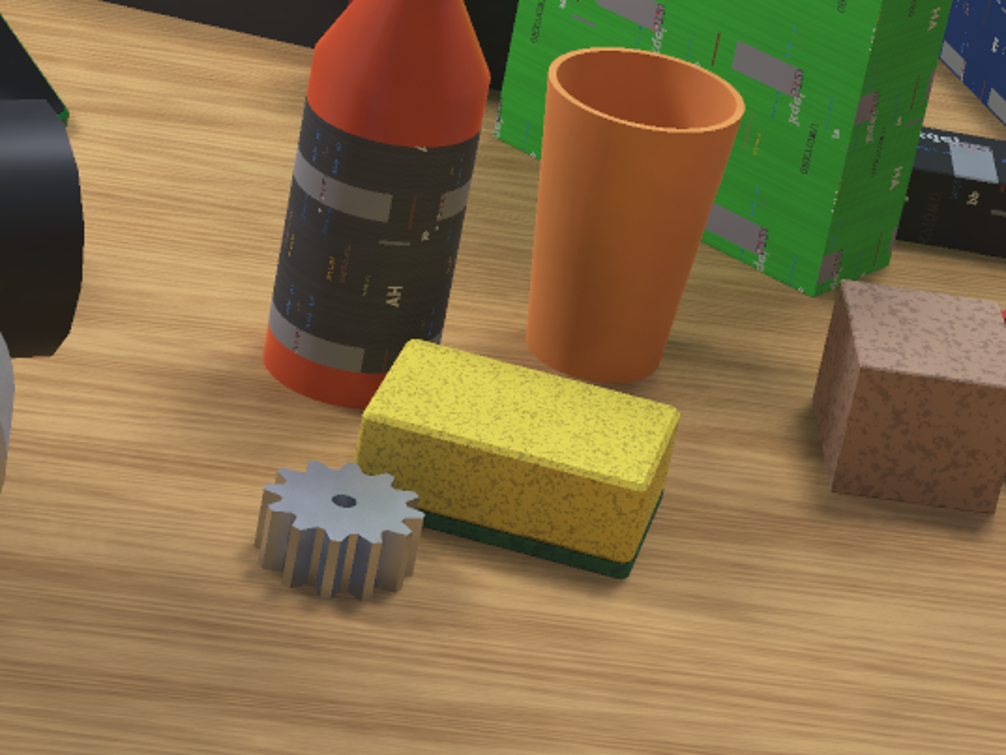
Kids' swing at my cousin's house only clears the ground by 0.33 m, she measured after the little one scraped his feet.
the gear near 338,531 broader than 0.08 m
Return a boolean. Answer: false
